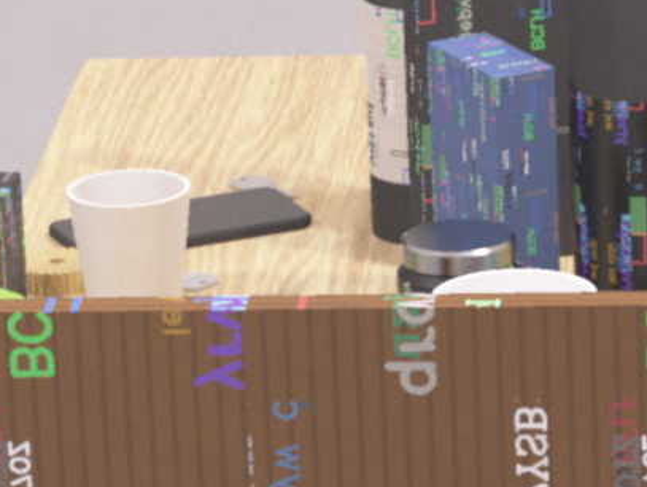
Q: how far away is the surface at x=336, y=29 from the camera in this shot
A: 7.08 meters.
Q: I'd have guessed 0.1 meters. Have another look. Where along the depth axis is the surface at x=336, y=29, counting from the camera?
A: 7.08 meters.
